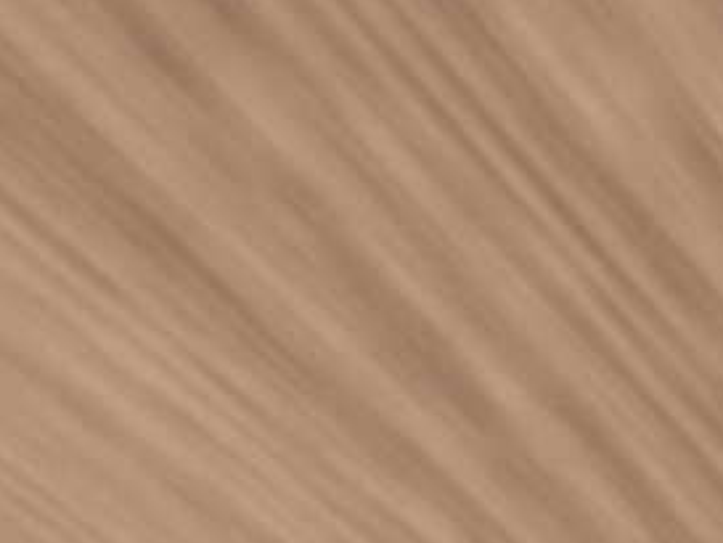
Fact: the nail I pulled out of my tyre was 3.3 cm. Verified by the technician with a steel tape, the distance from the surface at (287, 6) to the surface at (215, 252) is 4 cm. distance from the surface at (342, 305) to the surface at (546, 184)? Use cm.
It comes to 4 cm.
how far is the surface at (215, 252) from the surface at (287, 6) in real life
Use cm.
4 cm
